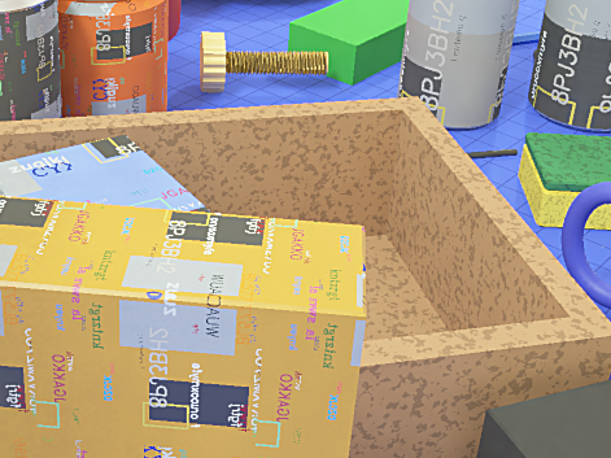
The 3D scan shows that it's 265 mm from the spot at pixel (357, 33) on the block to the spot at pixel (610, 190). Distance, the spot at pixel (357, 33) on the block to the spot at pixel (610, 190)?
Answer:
265 mm.
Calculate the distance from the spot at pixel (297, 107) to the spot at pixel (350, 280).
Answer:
270 mm.
